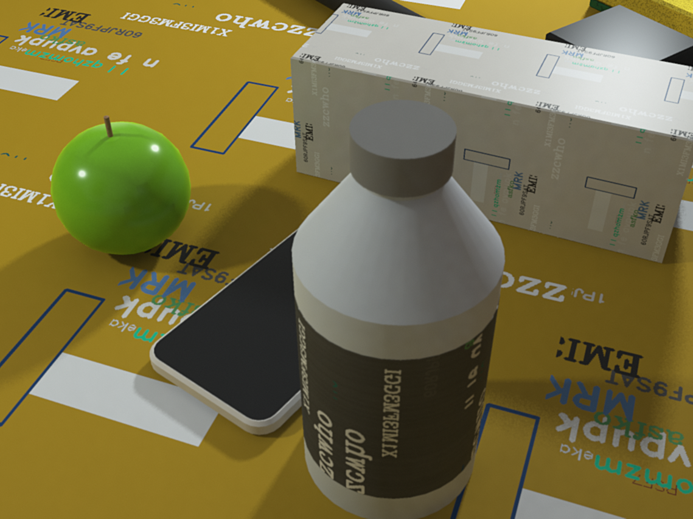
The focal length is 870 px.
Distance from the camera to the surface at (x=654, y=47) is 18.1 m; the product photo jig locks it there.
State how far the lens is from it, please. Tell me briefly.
18.1 m can't be right. It looks like about 18.1 in.
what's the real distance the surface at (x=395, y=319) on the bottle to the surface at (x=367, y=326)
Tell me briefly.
I'd say 0.3 in.
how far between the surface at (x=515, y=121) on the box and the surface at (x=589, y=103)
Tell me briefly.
Estimated: 1.3 in.
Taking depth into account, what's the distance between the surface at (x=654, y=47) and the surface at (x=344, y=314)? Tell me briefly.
roughly 11.6 in
